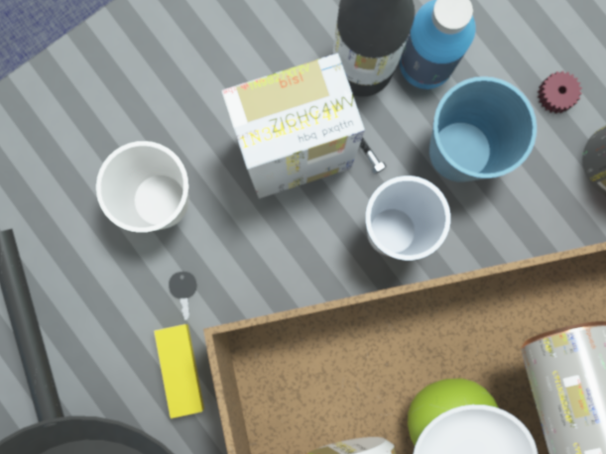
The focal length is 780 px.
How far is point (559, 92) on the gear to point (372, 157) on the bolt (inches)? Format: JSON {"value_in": 7.5}
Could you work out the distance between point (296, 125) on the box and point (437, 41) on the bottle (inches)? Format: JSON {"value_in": 6}
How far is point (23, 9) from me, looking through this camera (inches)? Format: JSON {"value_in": 58.7}
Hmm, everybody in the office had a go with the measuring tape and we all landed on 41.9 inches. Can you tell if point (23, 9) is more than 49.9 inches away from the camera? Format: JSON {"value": false}
